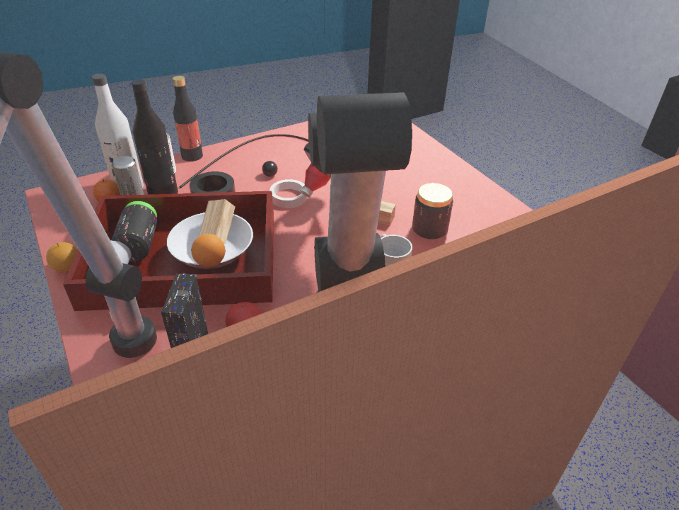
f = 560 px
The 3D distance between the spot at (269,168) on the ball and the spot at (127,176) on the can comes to 362 millimetres.
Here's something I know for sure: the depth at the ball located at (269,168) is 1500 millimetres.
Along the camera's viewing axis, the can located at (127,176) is 1323 millimetres out.
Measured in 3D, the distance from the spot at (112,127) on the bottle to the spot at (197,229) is 323 millimetres.
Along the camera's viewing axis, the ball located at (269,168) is 1500 millimetres out.
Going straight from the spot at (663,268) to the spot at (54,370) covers 2028 millimetres.
